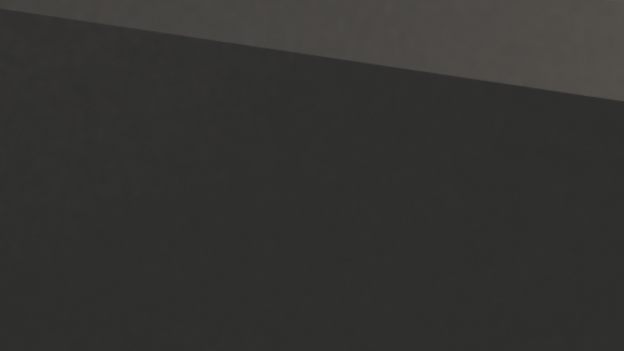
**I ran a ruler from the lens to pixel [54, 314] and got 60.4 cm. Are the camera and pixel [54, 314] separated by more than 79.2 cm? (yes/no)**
No.

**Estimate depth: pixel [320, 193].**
56.8 cm.

